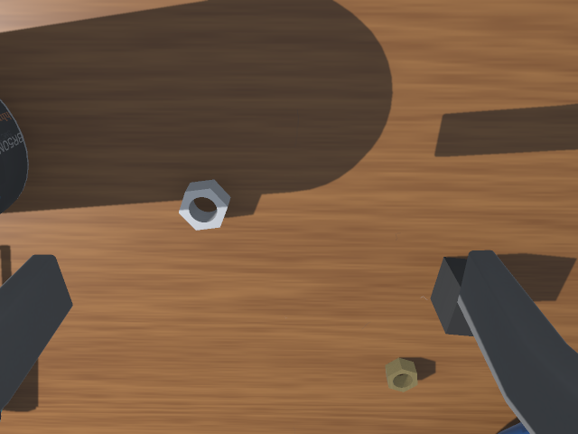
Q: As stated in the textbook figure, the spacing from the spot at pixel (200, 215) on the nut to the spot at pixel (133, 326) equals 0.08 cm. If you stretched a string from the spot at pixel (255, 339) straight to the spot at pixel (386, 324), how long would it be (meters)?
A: 0.07 m
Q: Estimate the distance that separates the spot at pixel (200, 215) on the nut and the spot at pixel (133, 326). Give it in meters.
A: 0.08 cm can't be right. It looks like about 0.08 m.
